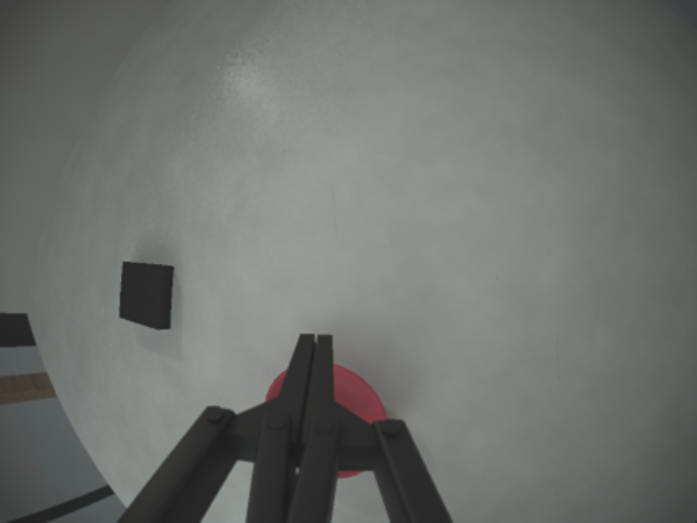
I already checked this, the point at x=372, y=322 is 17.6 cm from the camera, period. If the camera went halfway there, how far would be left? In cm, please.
8.8 cm

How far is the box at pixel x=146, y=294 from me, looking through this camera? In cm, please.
about 21.3 cm

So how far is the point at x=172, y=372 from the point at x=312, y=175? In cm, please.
about 19.6 cm

